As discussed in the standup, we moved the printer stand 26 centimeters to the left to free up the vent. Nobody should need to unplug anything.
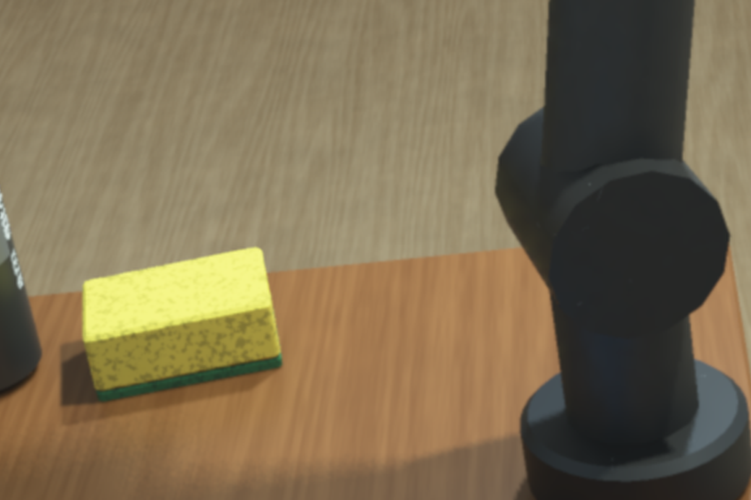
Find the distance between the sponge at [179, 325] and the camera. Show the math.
Actual size: about 9.3 cm
Opposite edges: (85, 343), (272, 306)
Size in pixels = sqrt((272 - 85)^2 + (343 - 306)^2) = 191 px
Focal length: about 2140 px
Depth = focal length * actual size / size in pixels = 2140 * 9.3 / 191 = 104.2 cm
